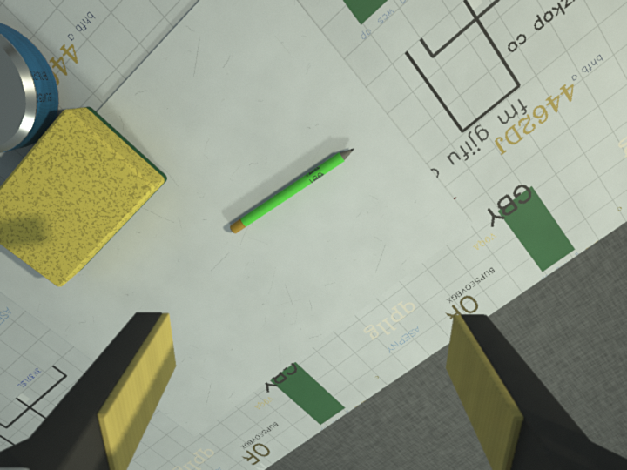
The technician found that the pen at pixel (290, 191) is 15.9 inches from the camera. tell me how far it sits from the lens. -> The camera is 15.9 inches from the pen at pixel (290, 191).
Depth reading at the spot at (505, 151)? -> It's 16.1 inches away.
